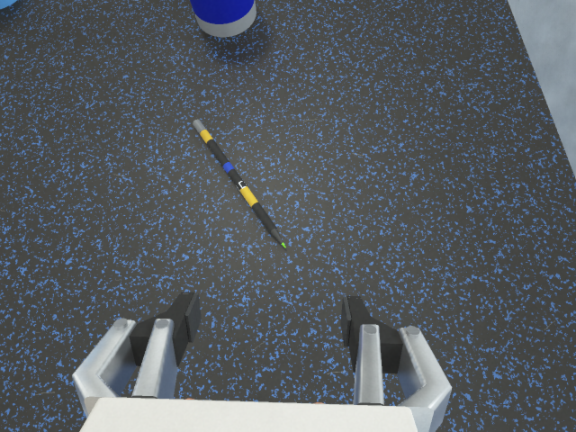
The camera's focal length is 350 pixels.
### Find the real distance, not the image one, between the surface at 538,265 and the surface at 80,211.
35.7 cm

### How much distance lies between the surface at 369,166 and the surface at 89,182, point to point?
23.6 cm

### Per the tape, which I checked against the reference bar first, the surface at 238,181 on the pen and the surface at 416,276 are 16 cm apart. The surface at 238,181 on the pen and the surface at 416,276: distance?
16 cm

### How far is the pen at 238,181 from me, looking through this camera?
29.4 cm

